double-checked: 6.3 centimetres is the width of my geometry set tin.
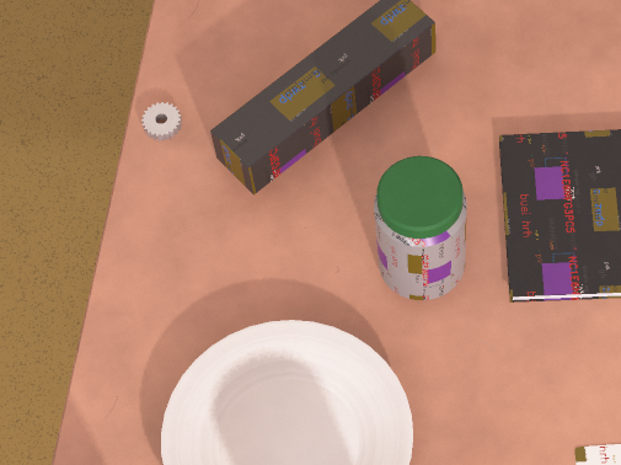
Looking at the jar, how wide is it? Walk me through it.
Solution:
Depth ≈ 114.4 cm
Edge pixels: (375, 228), (465, 228)
Apparent span = 465 - 375 = 90 px
Focal length ≈ 1670 px
Real span = depth × apparent span / focal length = 114.4 × 90 / 1670 = 6.2 cm
